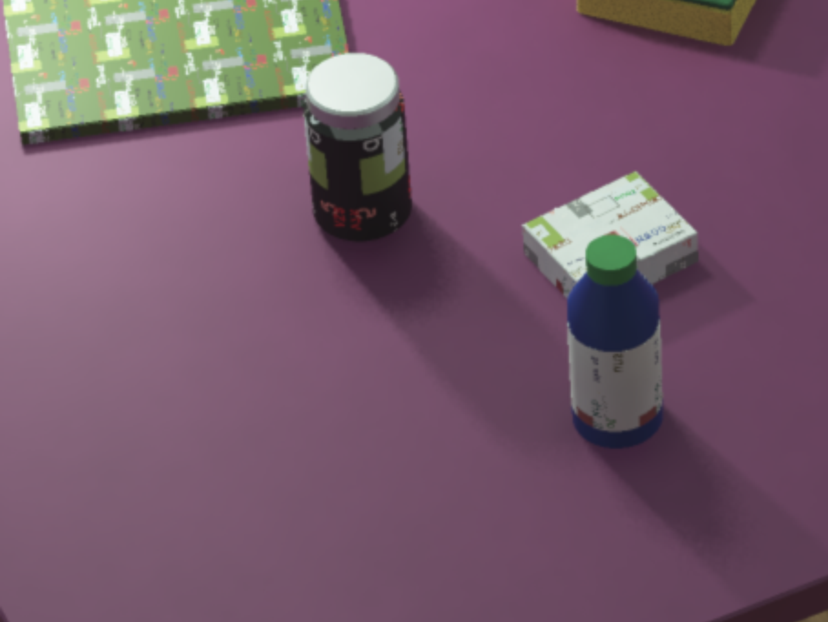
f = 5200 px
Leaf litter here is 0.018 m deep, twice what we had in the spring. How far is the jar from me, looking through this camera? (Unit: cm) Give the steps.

Real size ≈ 6.1 cm
Edges: (307, 151), (405, 143)
Apparent size = √((405 − 307)² + (151 − 143)²) = 98 px
Distance from the camera = focal length × real size ÷ apparent size = 5200 × 6.1 ÷ 98 = 323.7 cm
